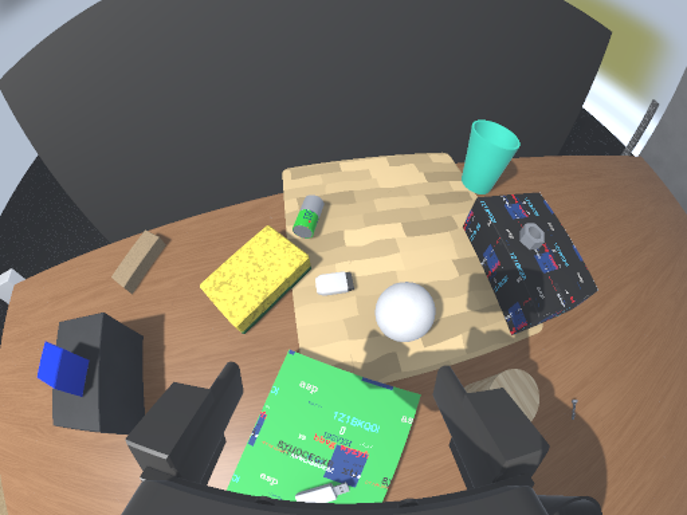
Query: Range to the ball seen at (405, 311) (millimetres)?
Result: 225 mm
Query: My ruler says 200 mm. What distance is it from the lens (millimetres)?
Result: 200 mm
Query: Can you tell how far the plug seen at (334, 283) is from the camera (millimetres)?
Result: 257 mm
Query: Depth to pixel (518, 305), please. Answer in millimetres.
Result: 218 mm
